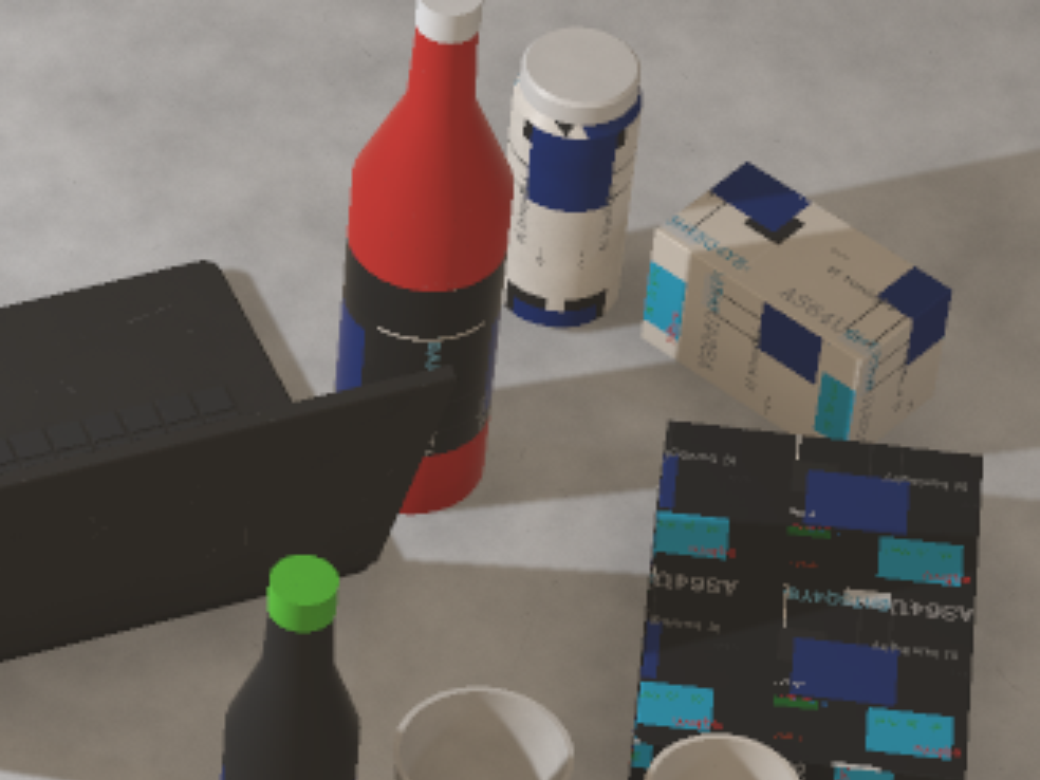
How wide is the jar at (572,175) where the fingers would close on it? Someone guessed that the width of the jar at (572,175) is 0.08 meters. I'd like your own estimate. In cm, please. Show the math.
Depth: about 310.1 cm
Edges: (513, 170), (630, 185)
Apparent span = sqrt((630 - 513)^2 + (185 - 170)^2) = 118 px
Focal length: about 6360 px
Real span = depth * apparent span / focal length = 310.1 * 118 / 6360 = 5.8 cm
